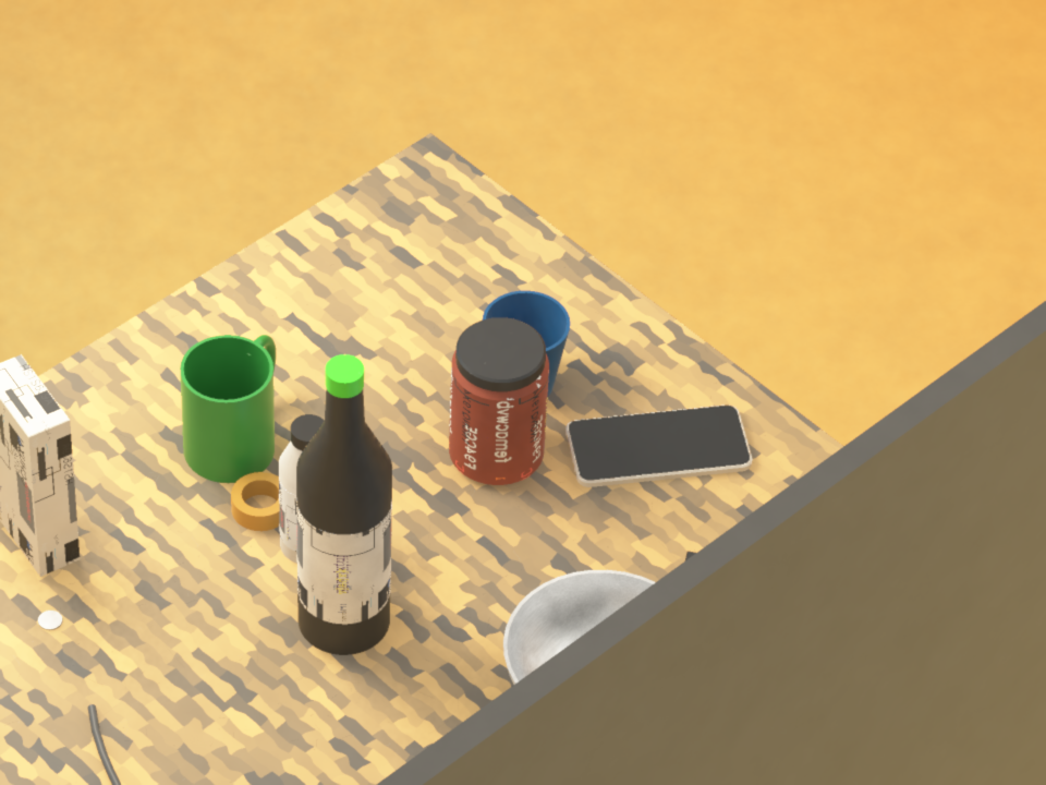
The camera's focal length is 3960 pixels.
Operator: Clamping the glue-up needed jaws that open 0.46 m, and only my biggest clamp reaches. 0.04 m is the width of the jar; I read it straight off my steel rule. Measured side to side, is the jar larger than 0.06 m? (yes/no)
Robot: no
